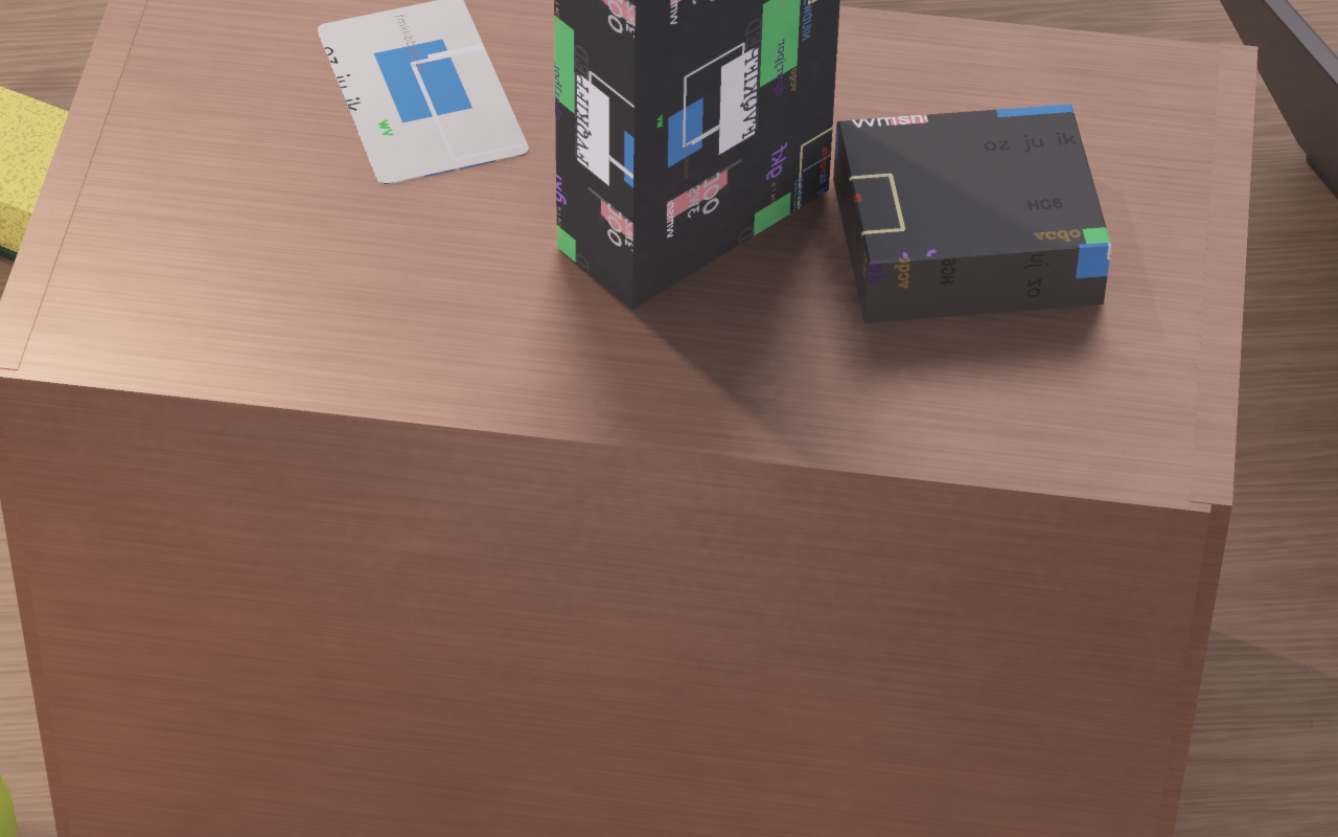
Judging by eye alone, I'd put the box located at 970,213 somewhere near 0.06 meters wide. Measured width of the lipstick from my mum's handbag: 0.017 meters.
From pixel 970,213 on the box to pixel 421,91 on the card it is 0.21 meters.
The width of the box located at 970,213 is 0.09 meters.
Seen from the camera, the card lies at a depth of 1.36 meters.
